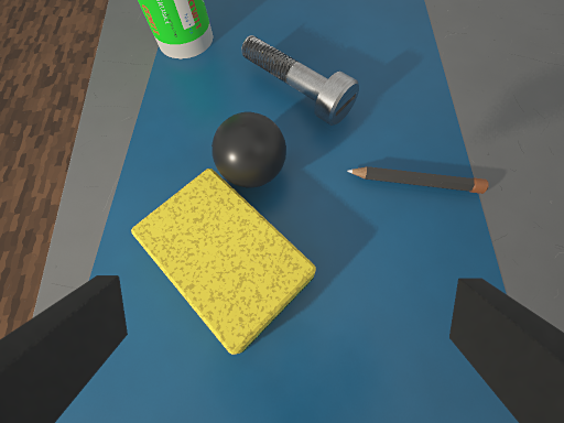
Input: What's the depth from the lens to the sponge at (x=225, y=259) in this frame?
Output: 17.7 cm from the camera.
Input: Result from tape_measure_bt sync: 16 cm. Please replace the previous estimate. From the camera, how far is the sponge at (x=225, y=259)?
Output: 16 cm.
